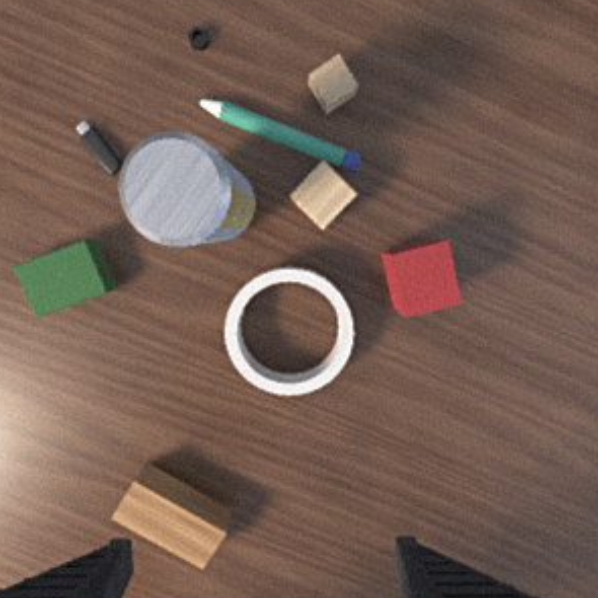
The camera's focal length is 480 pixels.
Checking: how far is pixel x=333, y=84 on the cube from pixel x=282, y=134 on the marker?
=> approximately 4.7 cm
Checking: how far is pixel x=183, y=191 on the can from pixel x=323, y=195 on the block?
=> approximately 12.4 cm
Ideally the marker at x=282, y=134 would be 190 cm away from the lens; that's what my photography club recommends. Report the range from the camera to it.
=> approximately 34 cm
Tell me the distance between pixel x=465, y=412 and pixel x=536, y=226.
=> approximately 15.2 cm
